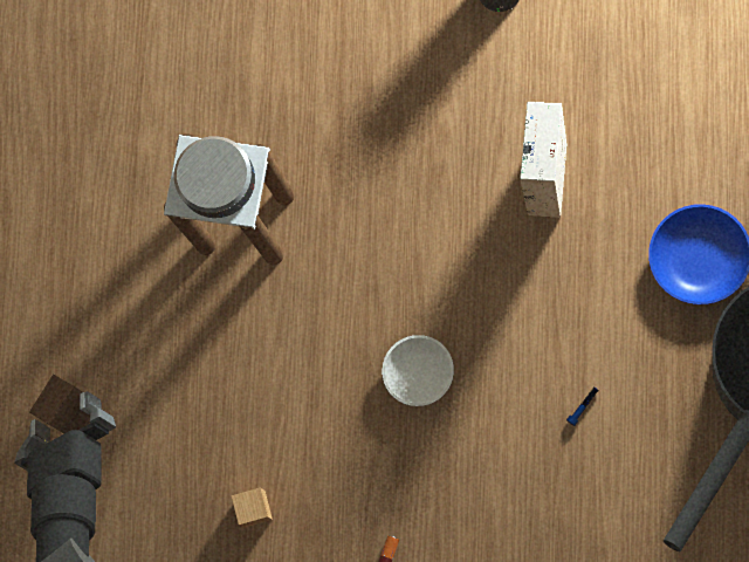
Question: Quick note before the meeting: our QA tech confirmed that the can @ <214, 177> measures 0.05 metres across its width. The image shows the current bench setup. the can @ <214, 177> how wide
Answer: 0.05 metres

